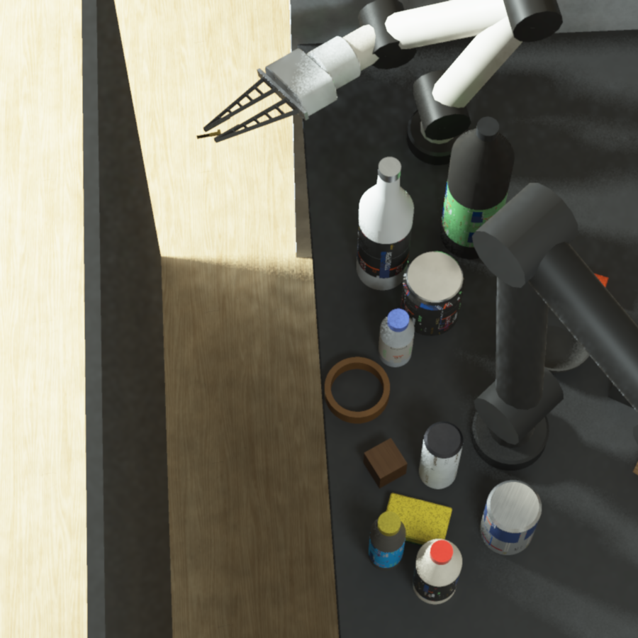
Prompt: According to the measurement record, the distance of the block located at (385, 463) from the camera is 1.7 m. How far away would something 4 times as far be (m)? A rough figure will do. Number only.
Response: 6.8

